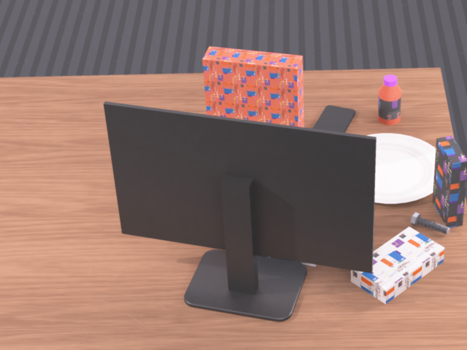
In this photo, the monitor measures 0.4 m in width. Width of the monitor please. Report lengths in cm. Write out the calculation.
Actual size = 40.0 cm (your figure)
Answer: 40.0 cm
